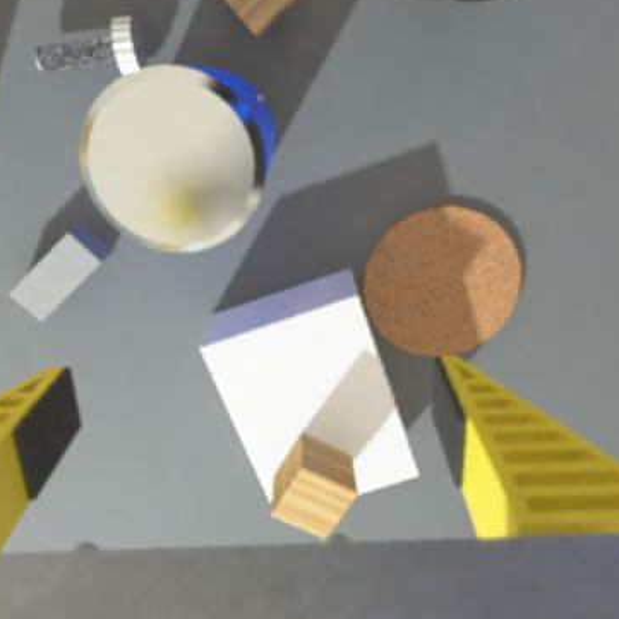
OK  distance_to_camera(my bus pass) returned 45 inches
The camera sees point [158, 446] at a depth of 15.8 inches.
